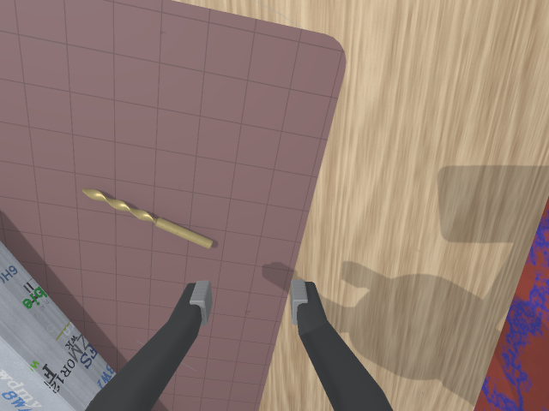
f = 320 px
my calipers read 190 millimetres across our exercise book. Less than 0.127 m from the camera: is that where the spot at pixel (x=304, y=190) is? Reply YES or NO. NO
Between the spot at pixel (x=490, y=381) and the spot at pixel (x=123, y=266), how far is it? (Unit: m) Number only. 0.534
